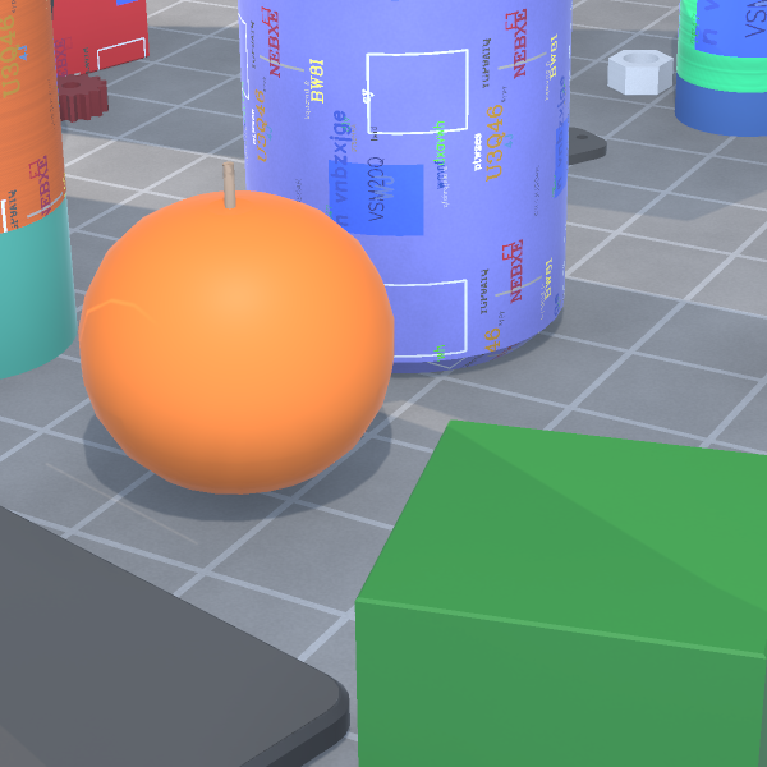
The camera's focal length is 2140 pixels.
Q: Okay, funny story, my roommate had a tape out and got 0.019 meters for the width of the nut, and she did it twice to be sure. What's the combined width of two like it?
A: 0.038 meters.
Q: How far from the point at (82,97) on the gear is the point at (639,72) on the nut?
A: About 0.171 meters.
